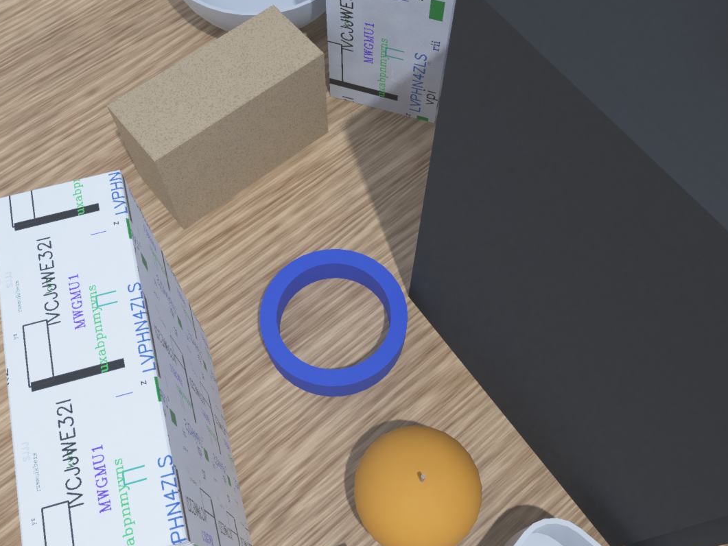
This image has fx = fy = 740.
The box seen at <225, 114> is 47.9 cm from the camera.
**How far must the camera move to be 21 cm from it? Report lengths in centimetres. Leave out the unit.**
26.9

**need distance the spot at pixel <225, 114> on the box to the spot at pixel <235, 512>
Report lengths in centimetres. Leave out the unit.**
24.6

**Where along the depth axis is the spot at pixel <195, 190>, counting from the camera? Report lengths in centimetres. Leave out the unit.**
51.7

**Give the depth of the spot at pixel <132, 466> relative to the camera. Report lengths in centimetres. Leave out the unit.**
26.4

